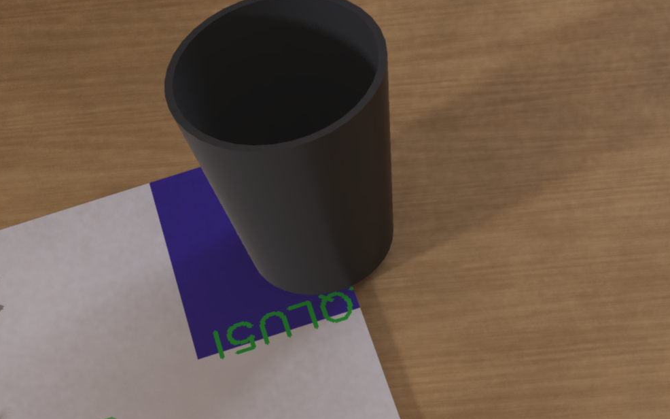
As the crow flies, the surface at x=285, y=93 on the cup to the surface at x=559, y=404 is 0.158 meters.
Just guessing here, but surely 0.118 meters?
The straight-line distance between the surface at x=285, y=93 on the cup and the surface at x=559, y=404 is 0.158 meters.
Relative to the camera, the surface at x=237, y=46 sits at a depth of 0.716 meters.
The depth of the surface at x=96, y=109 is 0.825 meters.
